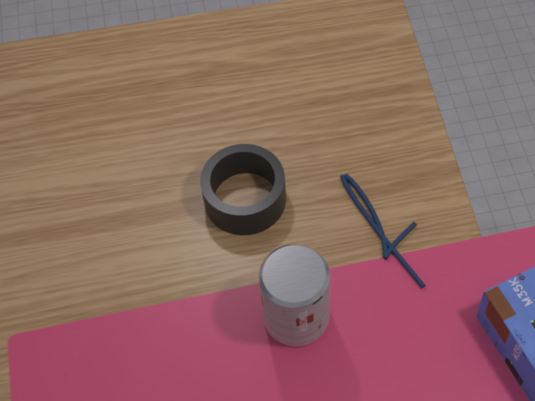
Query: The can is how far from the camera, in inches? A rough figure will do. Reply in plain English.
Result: 40 in, roughly.
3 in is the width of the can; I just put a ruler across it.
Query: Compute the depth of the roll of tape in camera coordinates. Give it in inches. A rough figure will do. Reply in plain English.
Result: 51 in from the camera.
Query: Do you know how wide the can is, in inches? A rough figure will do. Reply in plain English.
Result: From what you told me, 3 in.
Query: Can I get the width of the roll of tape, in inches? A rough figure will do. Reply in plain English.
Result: 4 in
